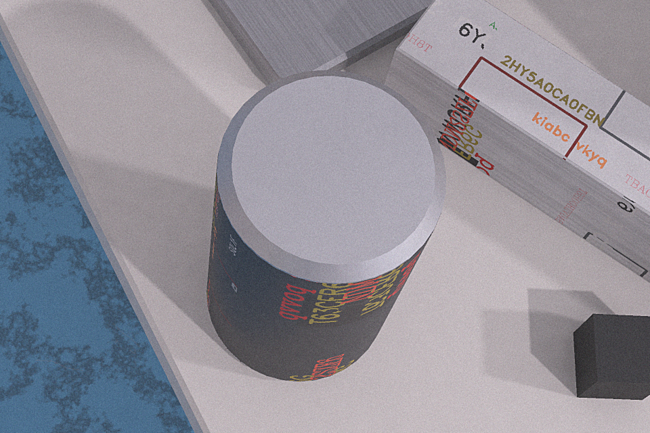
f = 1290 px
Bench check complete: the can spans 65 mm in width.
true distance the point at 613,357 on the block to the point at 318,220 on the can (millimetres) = 151
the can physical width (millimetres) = 65
